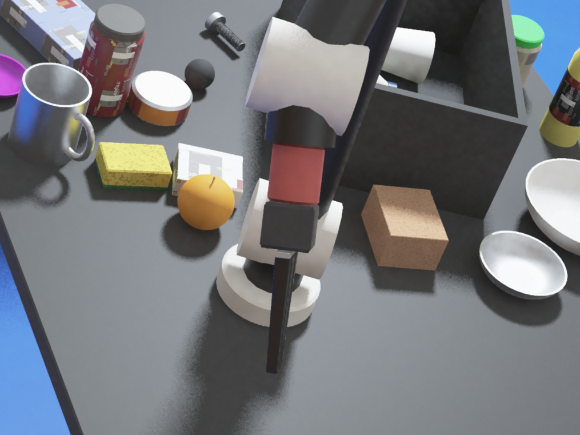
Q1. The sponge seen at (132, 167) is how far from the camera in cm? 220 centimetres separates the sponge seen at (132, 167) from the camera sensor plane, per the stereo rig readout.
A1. 220 centimetres

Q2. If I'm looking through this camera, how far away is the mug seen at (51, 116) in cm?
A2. roughly 215 centimetres

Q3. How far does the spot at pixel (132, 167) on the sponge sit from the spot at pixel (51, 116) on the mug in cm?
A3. roughly 12 centimetres

